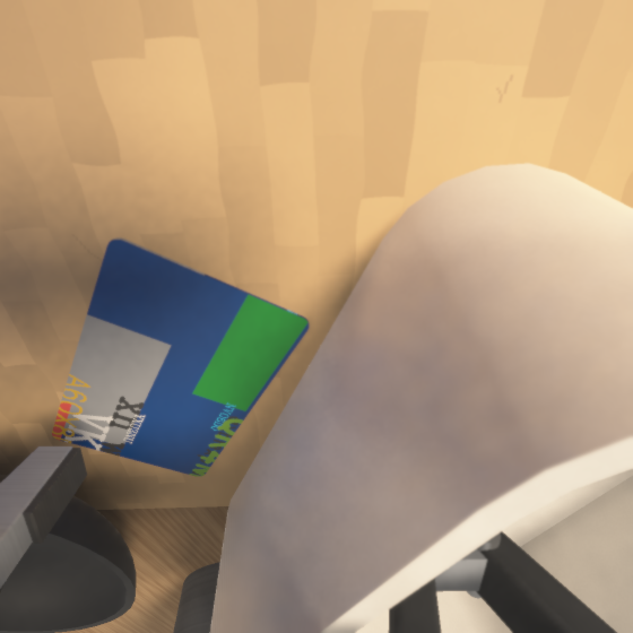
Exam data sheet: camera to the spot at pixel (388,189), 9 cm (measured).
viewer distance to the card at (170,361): 12 cm
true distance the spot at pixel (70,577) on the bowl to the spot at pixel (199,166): 20 cm
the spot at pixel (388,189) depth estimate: 9 cm
